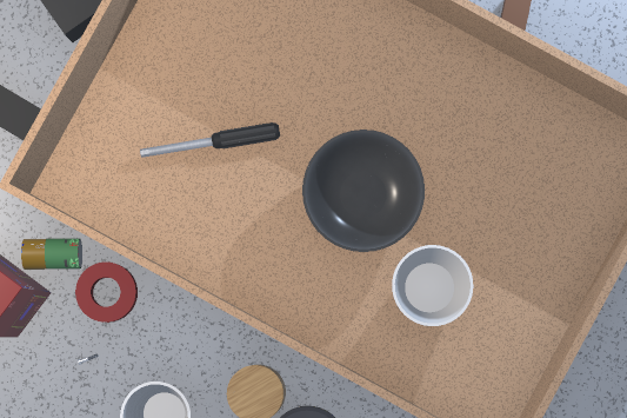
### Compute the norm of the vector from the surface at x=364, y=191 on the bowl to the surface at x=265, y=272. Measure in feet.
0.5 ft

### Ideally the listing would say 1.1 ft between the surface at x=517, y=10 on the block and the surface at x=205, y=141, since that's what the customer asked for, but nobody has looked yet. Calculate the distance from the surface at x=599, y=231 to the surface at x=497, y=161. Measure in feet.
Roughly 0.4 ft in a straight line.

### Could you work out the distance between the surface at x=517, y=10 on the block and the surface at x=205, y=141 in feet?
approx 1.2 ft

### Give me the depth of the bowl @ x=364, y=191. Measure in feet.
6.3 ft.

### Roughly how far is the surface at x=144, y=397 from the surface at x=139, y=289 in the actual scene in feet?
It's about 0.4 ft.

